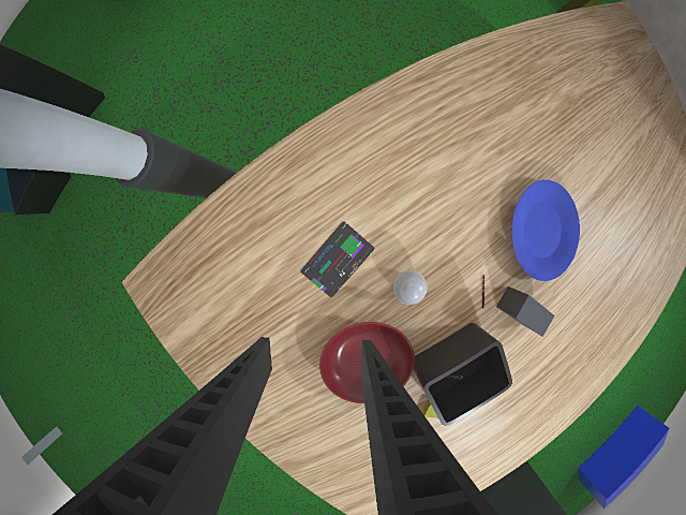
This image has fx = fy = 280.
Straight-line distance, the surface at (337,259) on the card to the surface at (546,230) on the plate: 32.7 centimeters.
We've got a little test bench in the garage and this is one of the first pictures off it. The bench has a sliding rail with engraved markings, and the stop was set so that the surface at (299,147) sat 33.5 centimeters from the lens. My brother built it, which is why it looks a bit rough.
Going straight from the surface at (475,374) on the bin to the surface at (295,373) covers 27.5 centimeters.
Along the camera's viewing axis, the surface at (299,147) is 33.5 centimeters out.
